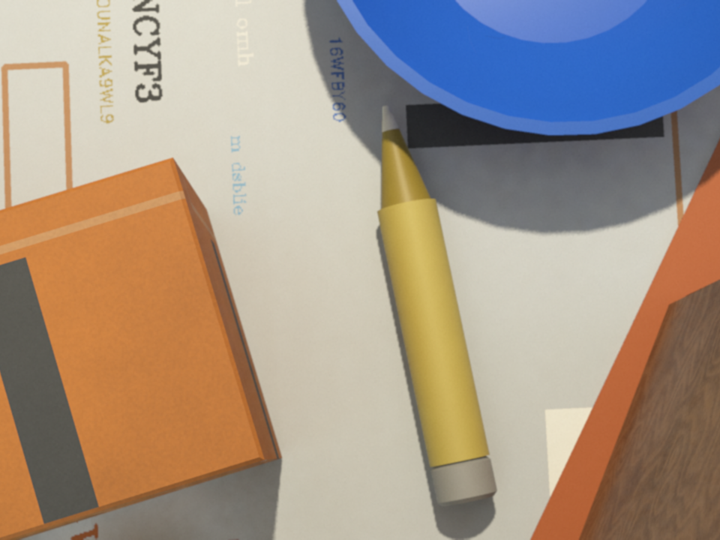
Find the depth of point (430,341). ~43 centimetres.
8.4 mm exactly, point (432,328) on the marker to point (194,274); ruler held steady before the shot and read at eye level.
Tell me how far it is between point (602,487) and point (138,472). ~12.5 centimetres.
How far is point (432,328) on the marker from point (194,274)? It looks closer to 8.4 centimetres, so I'd double-check that 8.4 mm.
